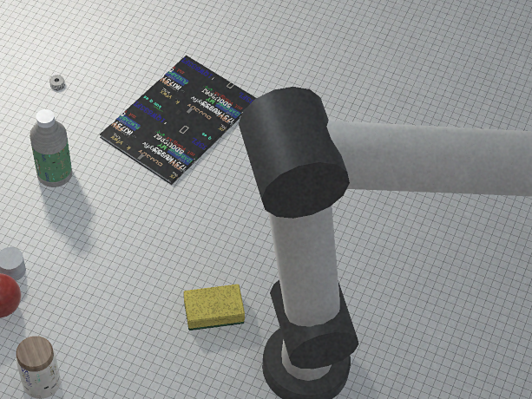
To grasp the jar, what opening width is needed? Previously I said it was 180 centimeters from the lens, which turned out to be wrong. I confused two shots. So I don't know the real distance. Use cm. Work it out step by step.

Distance from the camera ≈ 179.1 cm
Edge pixels: (19, 371), (56, 362)
Size in pixels = √((56 − 19)² + (371 − 362)²) = 38 px
Focal length ≈ 1180 px
Physical size = distance from the camera × size in pixels ÷ focal length = 179.1 × 38 ÷ 1180 = 5.8 cm
